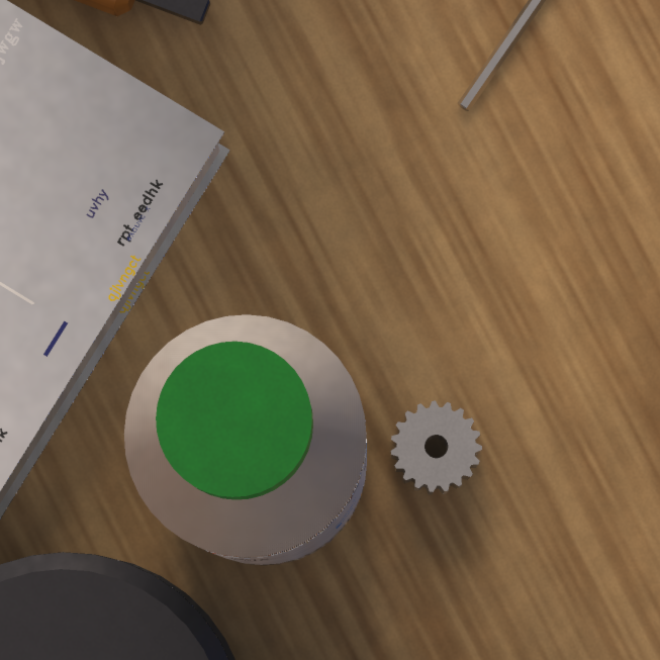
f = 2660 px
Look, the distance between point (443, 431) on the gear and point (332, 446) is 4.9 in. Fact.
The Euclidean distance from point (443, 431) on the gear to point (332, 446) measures 4.9 in.
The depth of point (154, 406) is 24.1 in.
